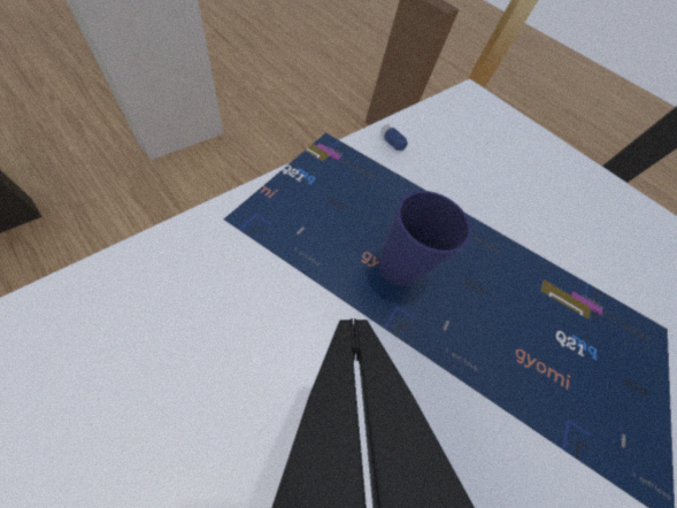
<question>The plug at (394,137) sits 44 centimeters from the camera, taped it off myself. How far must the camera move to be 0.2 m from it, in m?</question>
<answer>0.24 m</answer>
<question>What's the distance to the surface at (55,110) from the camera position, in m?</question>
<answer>approximately 1.579 m</answer>
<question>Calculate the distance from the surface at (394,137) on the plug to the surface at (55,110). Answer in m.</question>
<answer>approximately 2.101 m</answer>
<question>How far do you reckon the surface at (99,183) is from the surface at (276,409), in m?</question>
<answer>approximately 1.674 m</answer>
